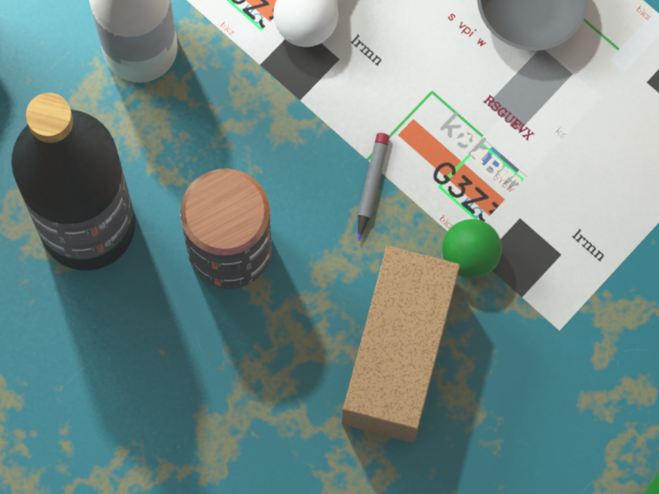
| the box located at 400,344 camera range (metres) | 1.9 |
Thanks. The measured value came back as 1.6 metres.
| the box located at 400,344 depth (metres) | 1.6 |
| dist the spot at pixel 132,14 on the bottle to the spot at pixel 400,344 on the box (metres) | 0.3 |
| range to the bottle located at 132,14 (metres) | 1.6 |
